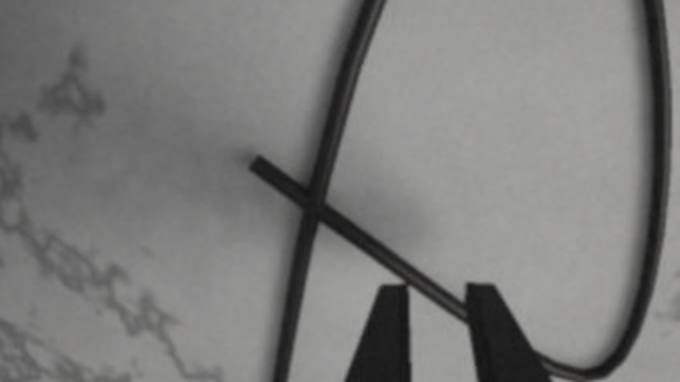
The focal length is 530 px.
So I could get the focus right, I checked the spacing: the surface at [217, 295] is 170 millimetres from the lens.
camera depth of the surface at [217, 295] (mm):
170
